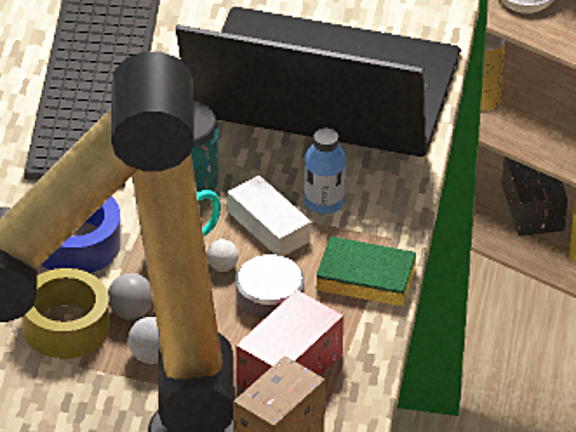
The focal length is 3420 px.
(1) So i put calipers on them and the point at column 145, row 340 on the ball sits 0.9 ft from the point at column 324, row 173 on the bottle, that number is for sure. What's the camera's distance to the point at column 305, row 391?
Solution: 10.1 ft from the camera.
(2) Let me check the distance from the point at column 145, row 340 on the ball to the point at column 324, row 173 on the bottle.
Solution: Straight line: 0.9 ft.
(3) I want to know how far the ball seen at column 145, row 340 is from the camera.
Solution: It's 10.6 ft away.
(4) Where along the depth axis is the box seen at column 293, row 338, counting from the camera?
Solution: That's 10.6 ft.
